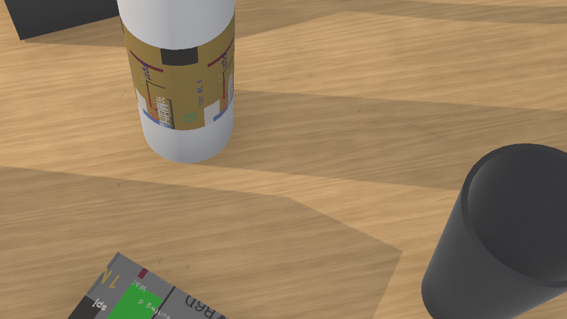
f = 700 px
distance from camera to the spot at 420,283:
42.2 cm
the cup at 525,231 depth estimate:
38.6 cm
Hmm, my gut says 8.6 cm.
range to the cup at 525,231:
38.6 cm
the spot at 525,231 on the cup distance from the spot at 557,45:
19.2 cm
